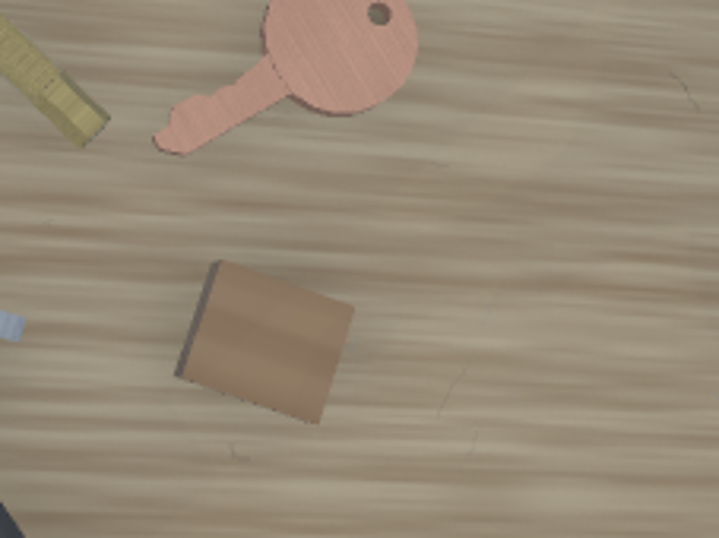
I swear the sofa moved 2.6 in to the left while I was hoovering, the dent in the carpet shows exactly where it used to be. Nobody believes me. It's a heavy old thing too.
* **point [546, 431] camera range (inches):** 7.8
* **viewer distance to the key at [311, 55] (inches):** 7.4
